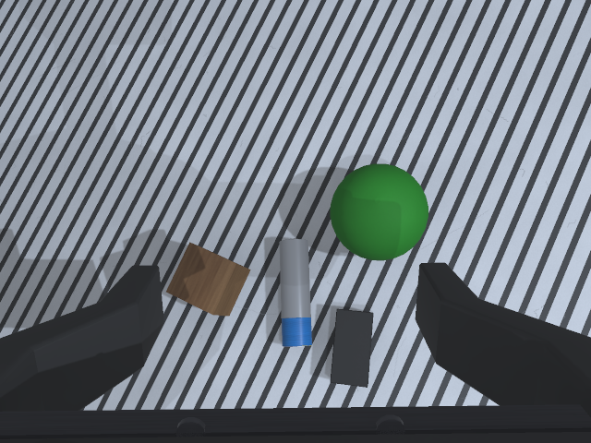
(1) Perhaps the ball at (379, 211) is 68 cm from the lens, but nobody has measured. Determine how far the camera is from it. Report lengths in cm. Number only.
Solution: 27.7
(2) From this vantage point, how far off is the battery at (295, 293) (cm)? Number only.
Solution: 31.4
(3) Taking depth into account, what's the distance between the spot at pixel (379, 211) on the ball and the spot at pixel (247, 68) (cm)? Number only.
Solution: 16
